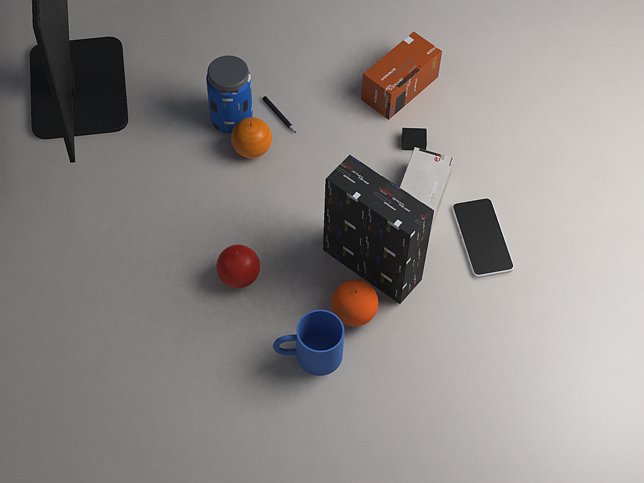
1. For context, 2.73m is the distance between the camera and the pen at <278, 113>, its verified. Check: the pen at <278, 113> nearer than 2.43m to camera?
no
